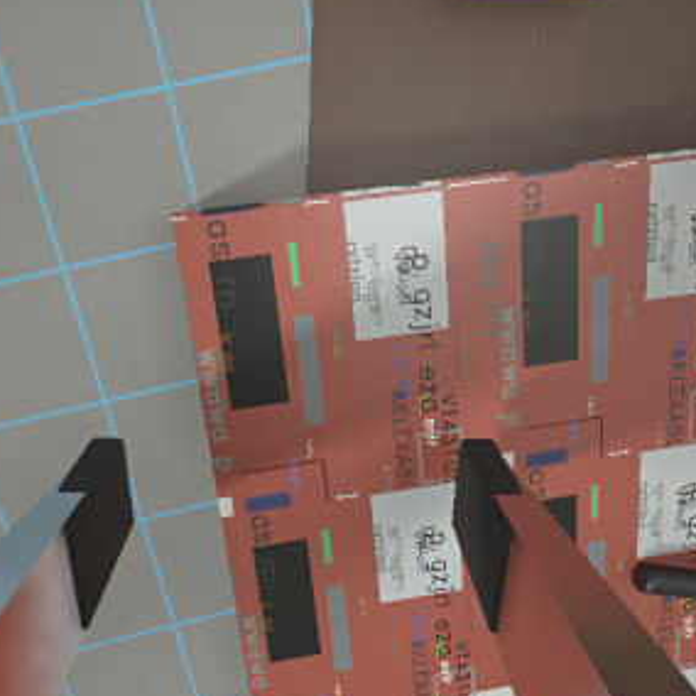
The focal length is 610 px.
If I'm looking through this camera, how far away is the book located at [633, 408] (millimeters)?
approximately 137 millimeters
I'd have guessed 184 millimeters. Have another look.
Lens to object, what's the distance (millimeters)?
approximately 137 millimeters
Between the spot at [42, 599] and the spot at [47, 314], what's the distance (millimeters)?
approximately 70 millimeters
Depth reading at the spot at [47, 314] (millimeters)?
approximately 130 millimeters
